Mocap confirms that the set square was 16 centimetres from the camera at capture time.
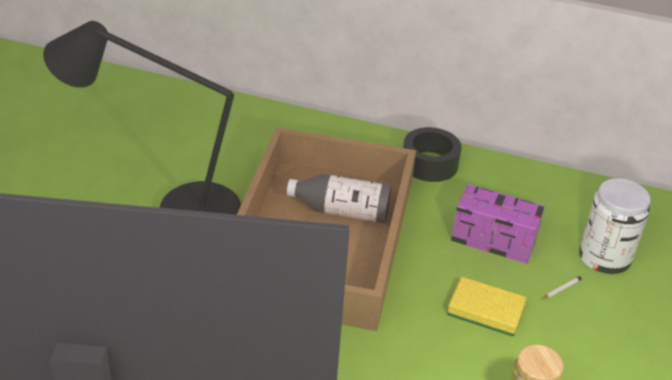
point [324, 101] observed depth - 205 centimetres
